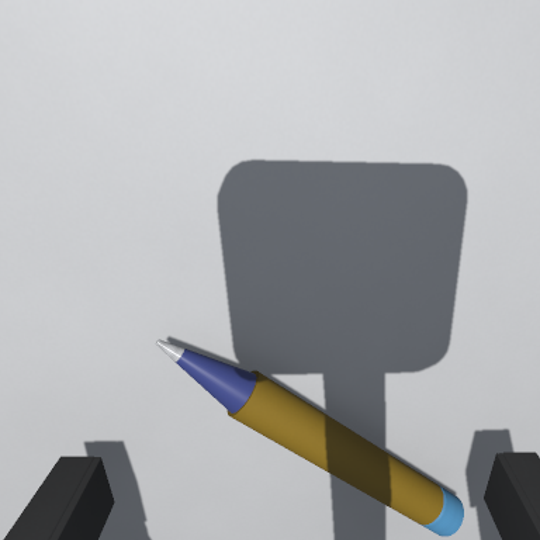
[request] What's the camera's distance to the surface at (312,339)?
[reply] 4.2 in
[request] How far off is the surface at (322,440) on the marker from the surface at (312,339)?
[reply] 1 in
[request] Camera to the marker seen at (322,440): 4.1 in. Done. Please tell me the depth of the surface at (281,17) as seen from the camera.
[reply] 3.3 in
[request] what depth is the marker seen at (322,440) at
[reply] 4.1 in
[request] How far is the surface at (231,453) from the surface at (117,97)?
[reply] 3.6 in
